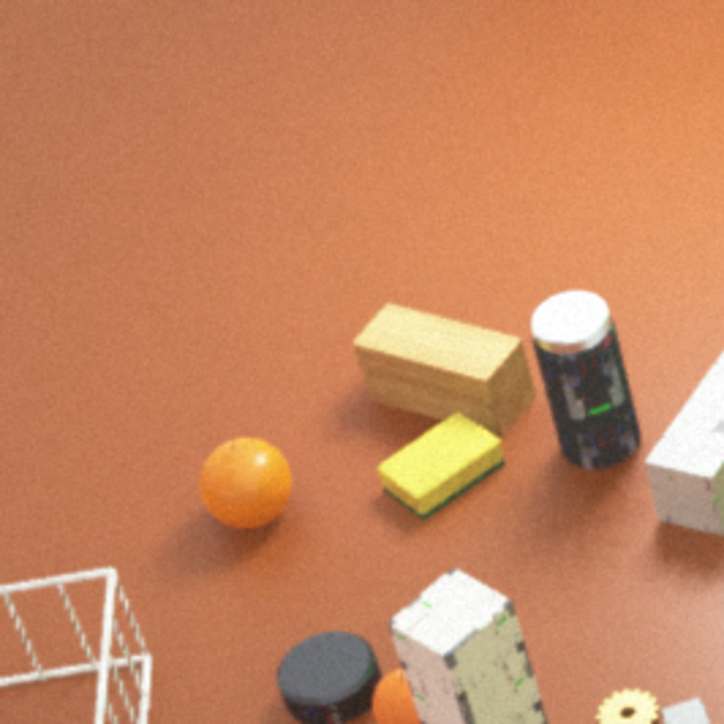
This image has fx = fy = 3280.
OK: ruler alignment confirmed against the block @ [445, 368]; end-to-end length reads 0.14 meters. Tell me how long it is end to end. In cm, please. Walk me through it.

True span ≈ 14.0 cm (given)
Answer: 14.0 cm
